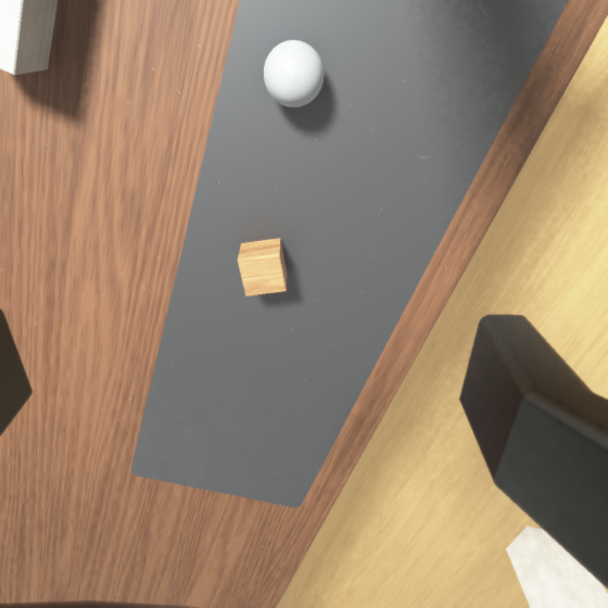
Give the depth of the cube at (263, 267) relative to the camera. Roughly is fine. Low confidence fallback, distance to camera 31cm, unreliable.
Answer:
Depth: 37cm.
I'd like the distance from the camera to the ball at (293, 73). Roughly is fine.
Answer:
The camera is 29cm from the ball at (293, 73).
